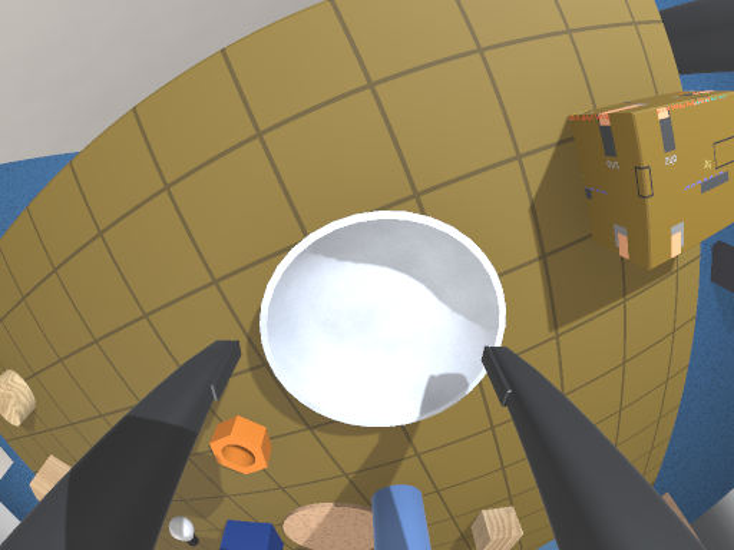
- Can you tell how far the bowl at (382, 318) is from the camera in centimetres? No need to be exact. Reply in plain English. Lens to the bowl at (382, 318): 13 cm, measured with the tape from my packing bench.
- The answer is 13 cm.
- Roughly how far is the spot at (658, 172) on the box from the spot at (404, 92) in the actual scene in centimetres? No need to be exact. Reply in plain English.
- 9 cm
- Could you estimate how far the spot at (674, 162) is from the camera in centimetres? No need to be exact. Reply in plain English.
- The camera is 8 cm from the spot at (674, 162).
